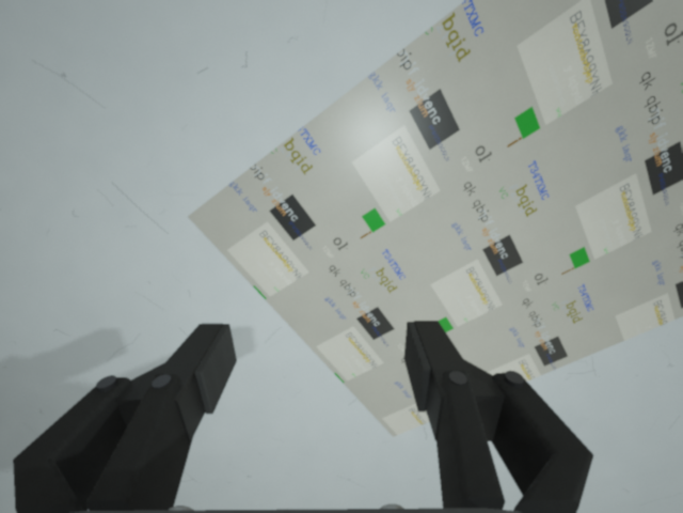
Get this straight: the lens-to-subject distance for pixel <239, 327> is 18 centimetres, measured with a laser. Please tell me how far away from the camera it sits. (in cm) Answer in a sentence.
I'll go with the given 18 centimetres.
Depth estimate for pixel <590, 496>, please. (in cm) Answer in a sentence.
That's 25.2 centimetres.
